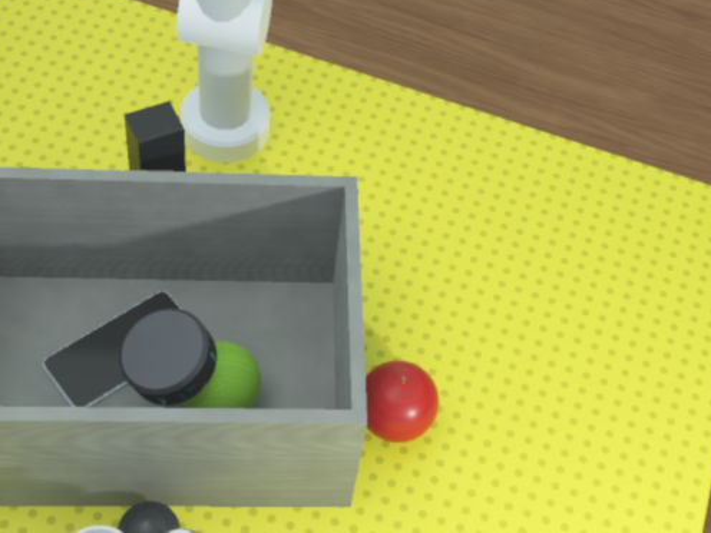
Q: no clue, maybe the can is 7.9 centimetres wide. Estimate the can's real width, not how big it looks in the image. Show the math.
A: Depth ≈ 117.1 cm
Endpoints: (135, 390), (201, 324)
Span in the image = √((201 - 135)² + (390 - 324)²) = 93 px
Focal length ≈ 1300 px
Physical span = depth × span in the image / focal length = 117.1 × 93 / 1300 = 8.4 cm
